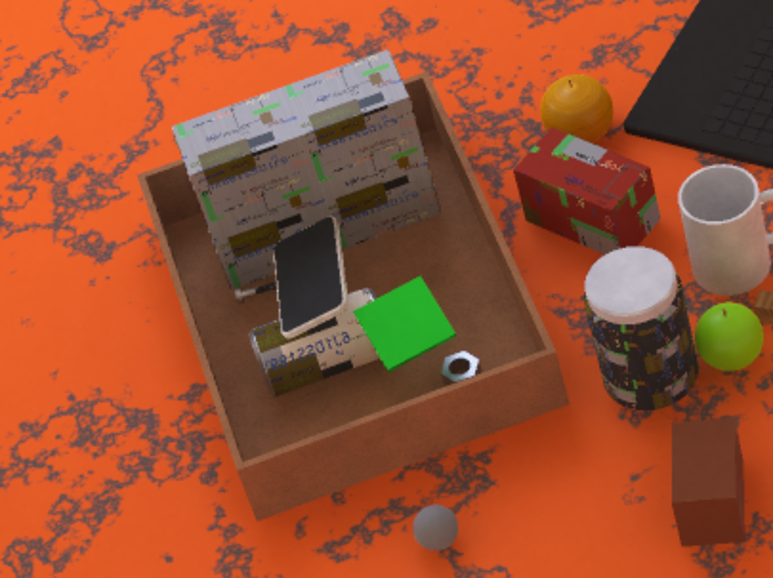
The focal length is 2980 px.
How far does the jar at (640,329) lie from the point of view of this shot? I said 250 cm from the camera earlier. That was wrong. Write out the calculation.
Physical size ≈ 8.4 cm
Edge pixels: (594, 339), (687, 317)
Apparent size = √((687 - 594)² + (339 - 317)²) = 96 px
Distance from the camera = focal length · physical size / apparent size = 2980 · 8.4 / 96 = 260.8 cm
